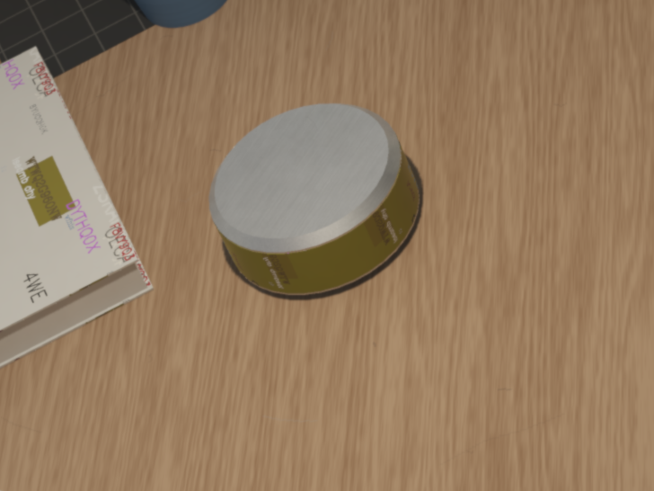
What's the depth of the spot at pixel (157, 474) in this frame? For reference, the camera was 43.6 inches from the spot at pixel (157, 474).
43.6 inches
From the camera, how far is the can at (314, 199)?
approximately 44.7 inches
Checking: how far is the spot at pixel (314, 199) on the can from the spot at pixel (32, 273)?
approximately 5.3 inches
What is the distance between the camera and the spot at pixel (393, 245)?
approximately 45 inches
